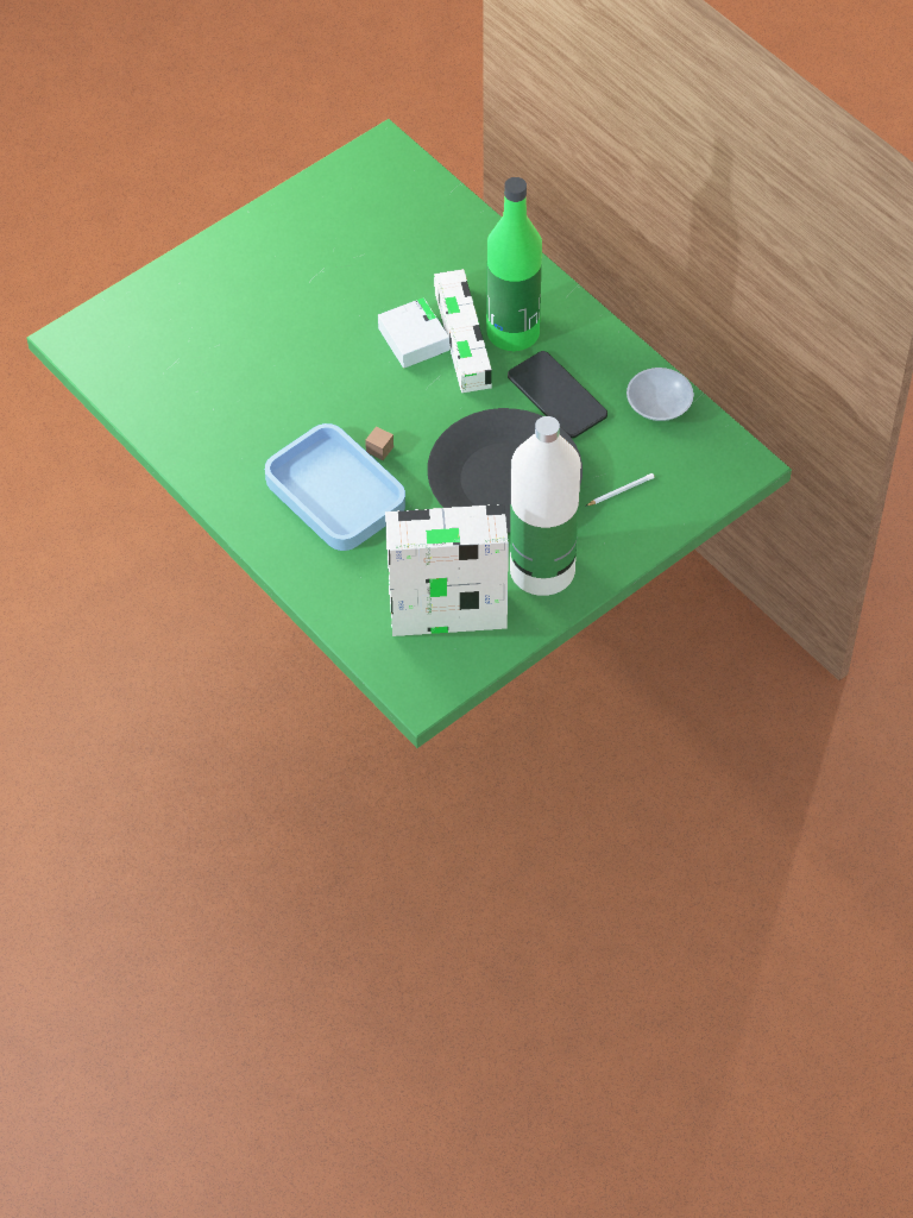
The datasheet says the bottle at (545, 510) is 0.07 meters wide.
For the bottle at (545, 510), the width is 0.07 meters.
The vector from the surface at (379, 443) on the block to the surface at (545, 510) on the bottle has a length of 0.3 meters.
